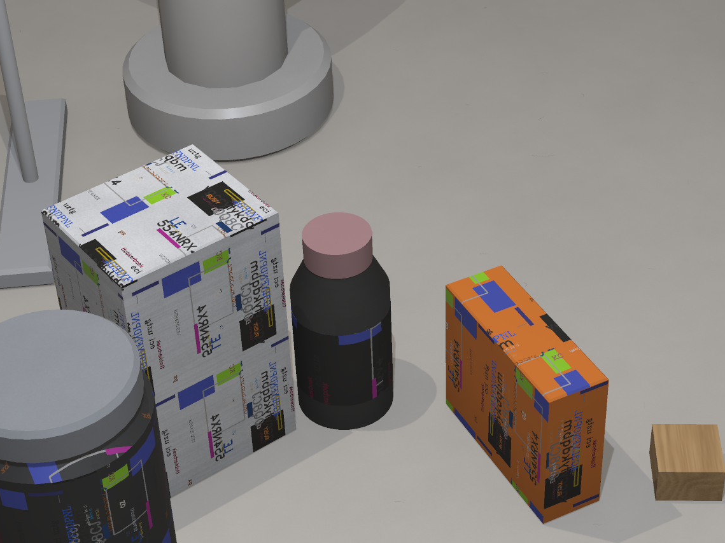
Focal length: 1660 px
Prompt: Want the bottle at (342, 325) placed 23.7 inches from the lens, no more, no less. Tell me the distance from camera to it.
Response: 28.1 inches or so.

